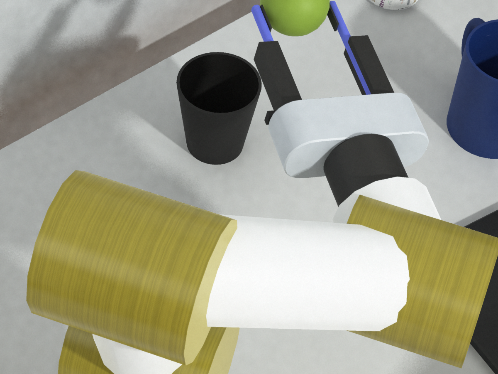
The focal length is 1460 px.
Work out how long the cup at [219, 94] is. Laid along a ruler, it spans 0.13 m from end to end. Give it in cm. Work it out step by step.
Actual span = 13.0 cm (your figure)
There's nothing to calculate: the length is 13.0 cm.
